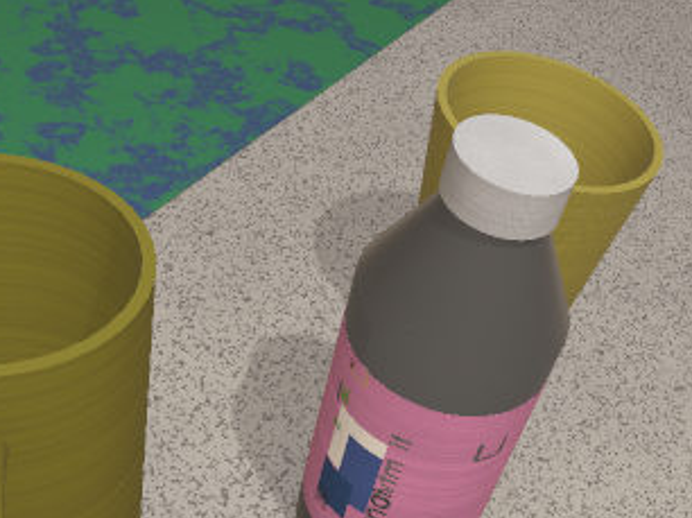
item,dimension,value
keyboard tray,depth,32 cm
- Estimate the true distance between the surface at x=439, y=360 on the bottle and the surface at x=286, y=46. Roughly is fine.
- 221 cm.
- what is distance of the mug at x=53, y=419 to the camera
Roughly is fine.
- 21 cm.
